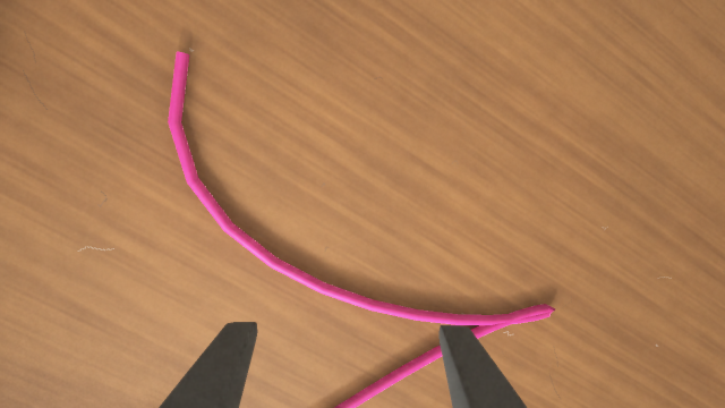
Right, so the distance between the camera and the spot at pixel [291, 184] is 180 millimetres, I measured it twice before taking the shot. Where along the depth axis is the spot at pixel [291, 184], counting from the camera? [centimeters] That's given as 18 cm.
